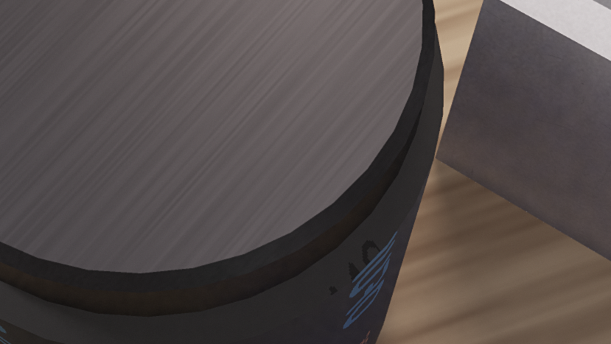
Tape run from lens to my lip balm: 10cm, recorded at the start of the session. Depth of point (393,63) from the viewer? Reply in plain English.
18cm or so.
